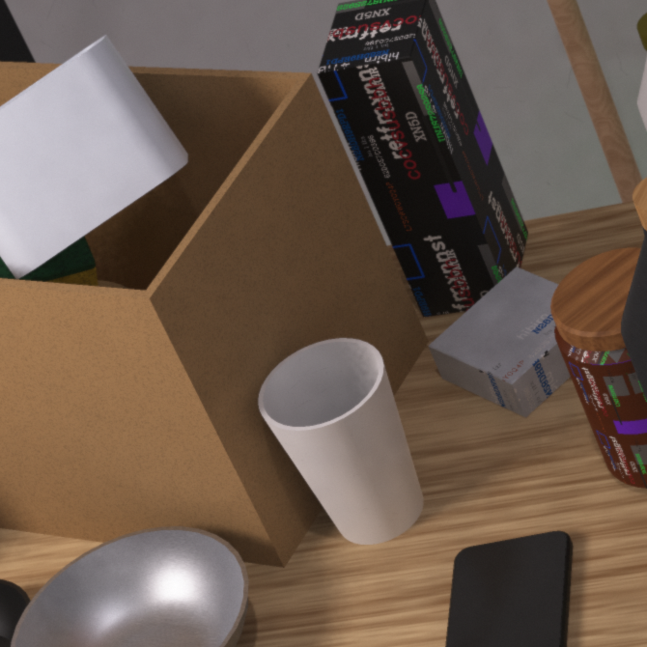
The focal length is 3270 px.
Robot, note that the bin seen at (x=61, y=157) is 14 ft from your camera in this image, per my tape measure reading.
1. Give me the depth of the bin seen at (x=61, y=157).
14 ft
